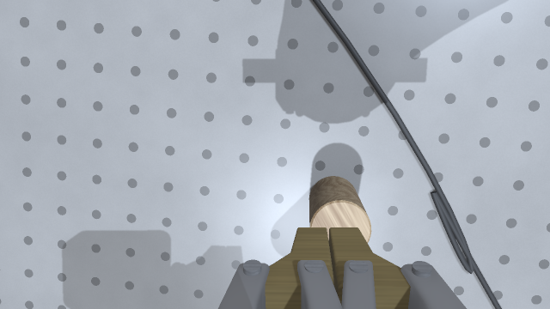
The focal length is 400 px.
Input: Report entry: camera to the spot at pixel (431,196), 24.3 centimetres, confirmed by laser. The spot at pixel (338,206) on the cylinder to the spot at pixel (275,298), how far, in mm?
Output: 101 mm
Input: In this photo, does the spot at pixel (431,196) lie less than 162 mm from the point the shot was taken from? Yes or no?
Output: no
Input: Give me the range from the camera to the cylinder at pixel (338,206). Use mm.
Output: 193 mm
